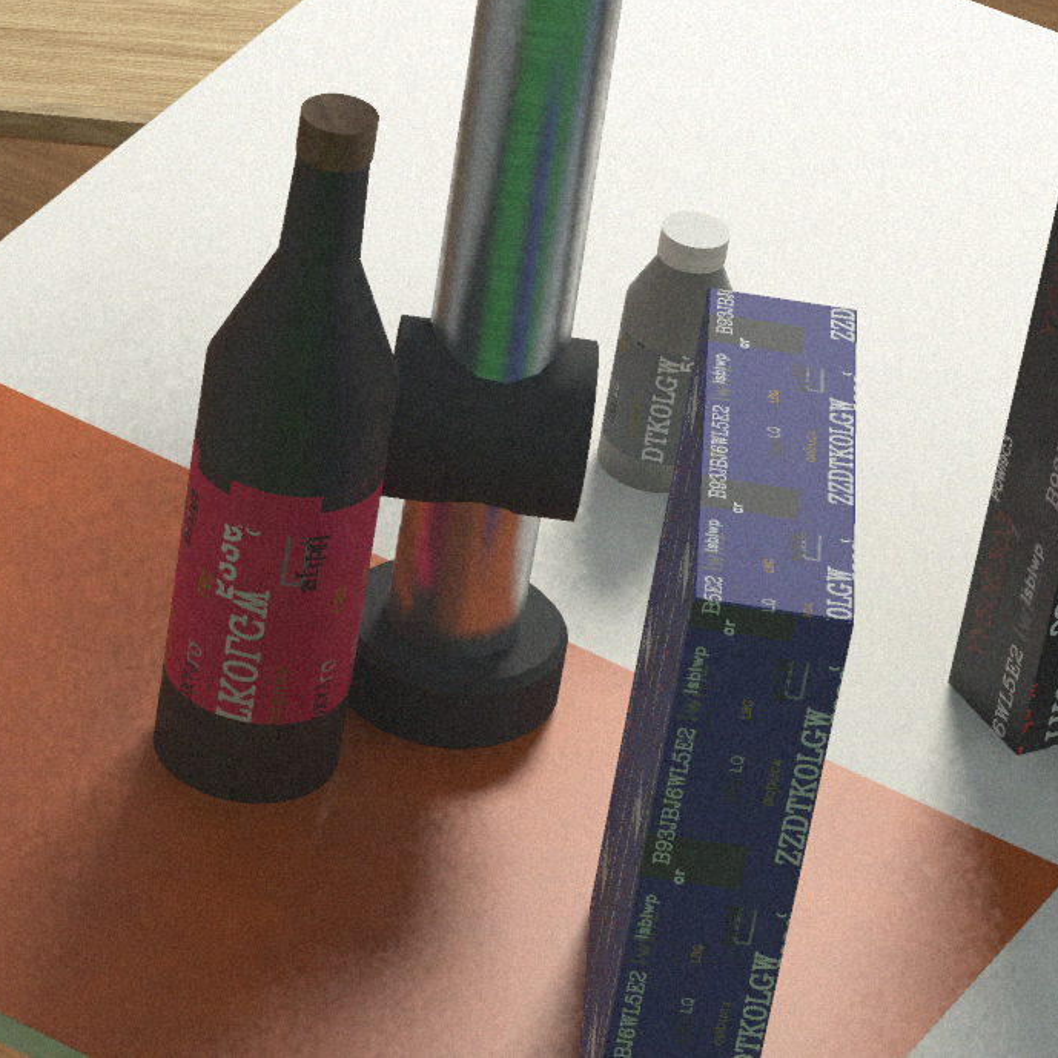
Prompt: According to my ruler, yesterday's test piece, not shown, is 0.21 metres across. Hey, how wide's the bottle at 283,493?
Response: 0.07 metres

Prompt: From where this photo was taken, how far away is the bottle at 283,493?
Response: 2.31 metres

